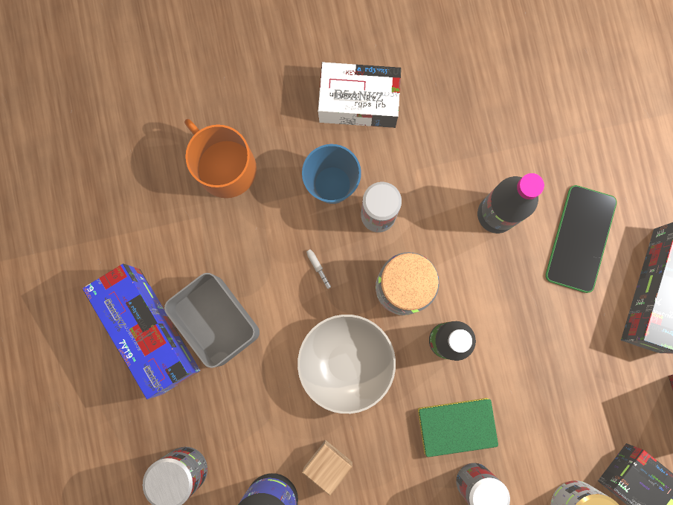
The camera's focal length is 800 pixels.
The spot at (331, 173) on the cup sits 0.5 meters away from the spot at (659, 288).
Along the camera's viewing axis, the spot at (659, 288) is 1.106 meters out.
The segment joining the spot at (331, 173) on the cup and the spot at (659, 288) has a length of 0.5 meters.
